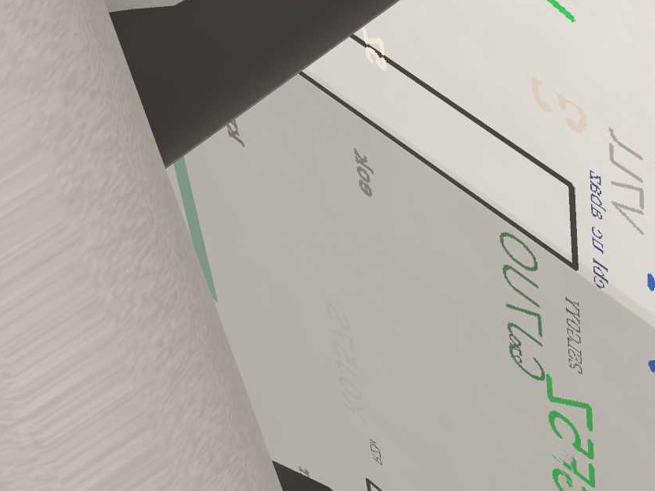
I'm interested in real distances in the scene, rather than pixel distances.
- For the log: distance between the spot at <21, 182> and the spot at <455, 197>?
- 61.3 centimetres.
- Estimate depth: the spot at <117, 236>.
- 31.6 centimetres.
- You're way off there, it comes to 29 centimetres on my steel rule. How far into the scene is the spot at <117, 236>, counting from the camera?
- 29 centimetres.
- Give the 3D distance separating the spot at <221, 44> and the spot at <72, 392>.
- 8.2 centimetres.
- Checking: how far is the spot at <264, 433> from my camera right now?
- 115.1 centimetres.
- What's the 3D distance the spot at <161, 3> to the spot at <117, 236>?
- 6.4 centimetres.
